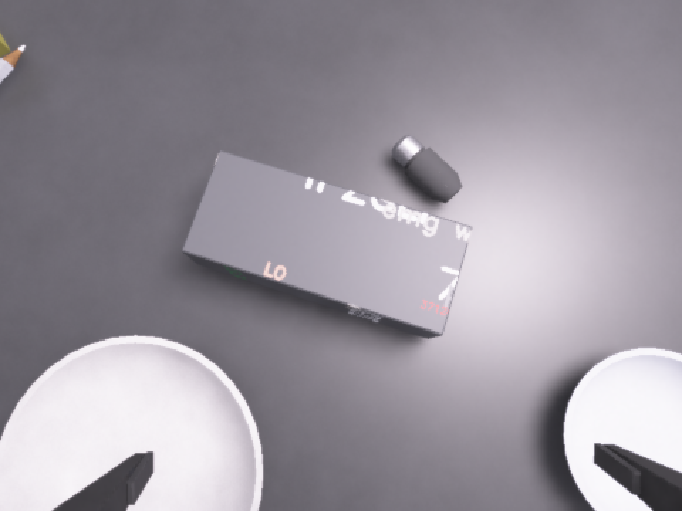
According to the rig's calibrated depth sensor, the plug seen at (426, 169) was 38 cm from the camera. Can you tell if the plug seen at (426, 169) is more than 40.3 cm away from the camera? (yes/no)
No.
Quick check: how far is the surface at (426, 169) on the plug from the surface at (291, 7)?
18.1 cm.
